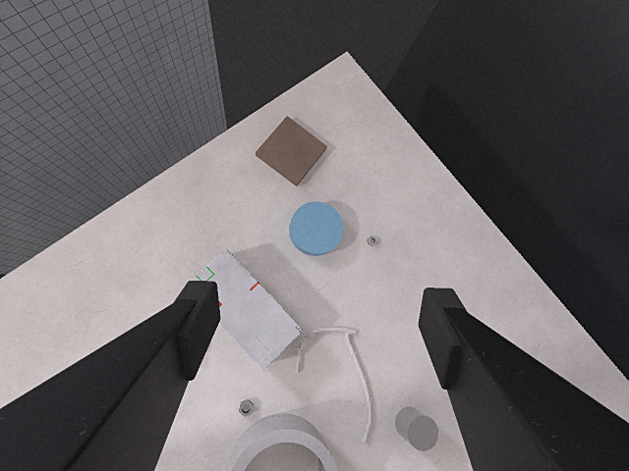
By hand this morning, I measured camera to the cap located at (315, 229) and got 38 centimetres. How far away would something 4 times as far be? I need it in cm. That comes to 152 centimetres.
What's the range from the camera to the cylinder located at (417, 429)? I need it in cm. Depth: 34 centimetres.
